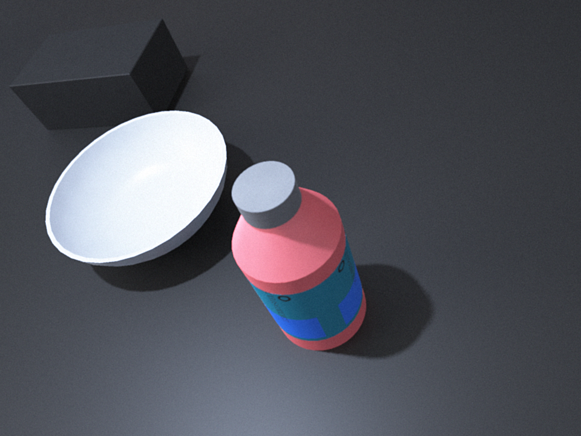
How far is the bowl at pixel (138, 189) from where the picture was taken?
About 42.6 cm.
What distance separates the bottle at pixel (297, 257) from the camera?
About 22.9 cm.
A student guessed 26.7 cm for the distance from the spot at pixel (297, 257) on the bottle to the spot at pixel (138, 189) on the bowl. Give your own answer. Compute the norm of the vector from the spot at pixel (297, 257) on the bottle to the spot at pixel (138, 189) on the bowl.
About 24.3 cm.
